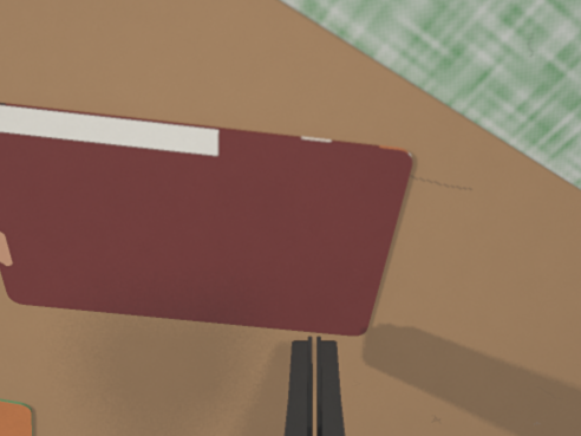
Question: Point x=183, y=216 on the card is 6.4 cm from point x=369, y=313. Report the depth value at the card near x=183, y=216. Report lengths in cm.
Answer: 16.3 cm

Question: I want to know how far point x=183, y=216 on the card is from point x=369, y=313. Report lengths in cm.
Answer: 6.4 cm

